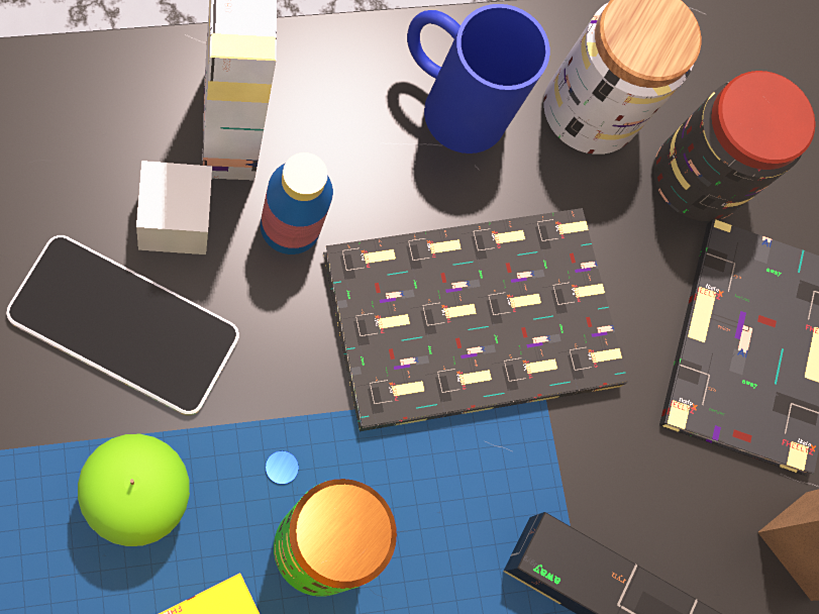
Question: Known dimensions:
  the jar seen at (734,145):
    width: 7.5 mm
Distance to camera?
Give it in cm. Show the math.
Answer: 7.5 mm can't be right, so I'll go by the picture.
Actual span: about 7.5 cm
Endpoints: (702, 105), (766, 187)
Span in pixels = sqrt((766 - 702)^2 + (187 - 105)^2) = 104 px
Focal length: about 1180 px
Distance from the camera = focal length * actual span / span in pixels = 1180 * 7.5 / 104 = 85.1 cm
